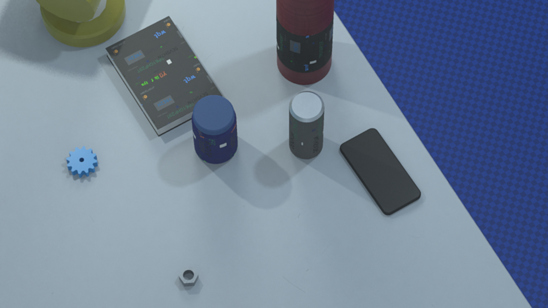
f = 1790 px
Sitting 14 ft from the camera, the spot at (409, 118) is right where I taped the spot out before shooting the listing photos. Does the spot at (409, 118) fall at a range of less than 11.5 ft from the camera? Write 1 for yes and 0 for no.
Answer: 0
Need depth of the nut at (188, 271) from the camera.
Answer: Roughly 9.8 ft
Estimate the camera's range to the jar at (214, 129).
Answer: Roughly 9.8 ft
